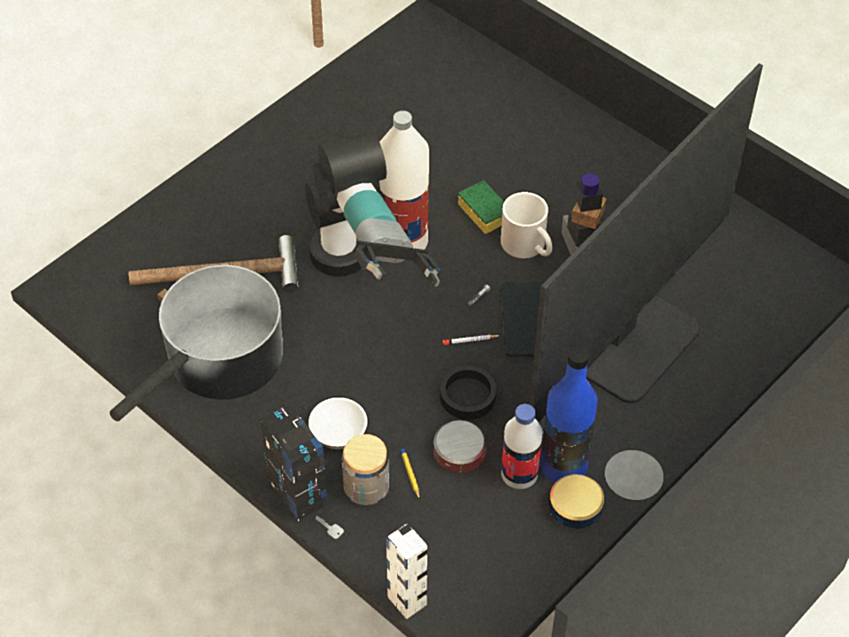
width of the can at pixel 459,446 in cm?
Approx. 8 cm.
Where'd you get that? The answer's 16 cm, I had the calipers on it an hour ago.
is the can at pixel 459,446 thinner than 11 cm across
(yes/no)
No.
